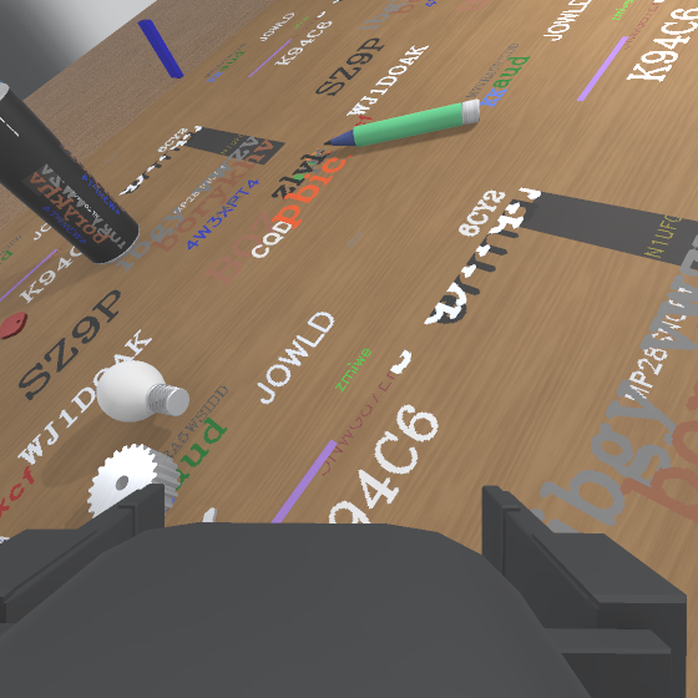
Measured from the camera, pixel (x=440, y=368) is 8.5 inches away.
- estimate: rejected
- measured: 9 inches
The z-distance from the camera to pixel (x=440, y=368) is 9 inches.
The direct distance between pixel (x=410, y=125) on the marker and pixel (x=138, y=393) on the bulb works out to 11.4 inches.
